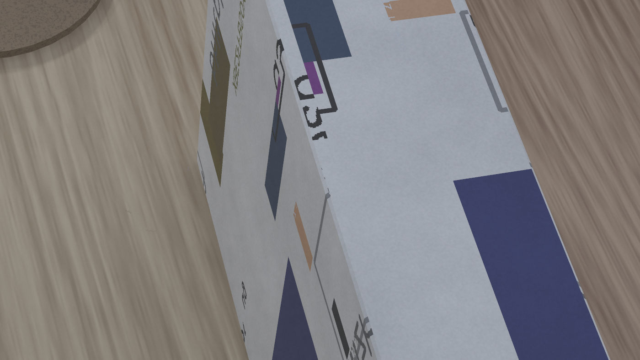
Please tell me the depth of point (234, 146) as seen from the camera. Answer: Point (234, 146) has a depth from the camera of 53.7 cm.
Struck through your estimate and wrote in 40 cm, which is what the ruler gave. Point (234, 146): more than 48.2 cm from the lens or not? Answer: no
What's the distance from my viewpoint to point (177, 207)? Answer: Relative to the camera, point (177, 207) sits at a depth of 45.2 cm.
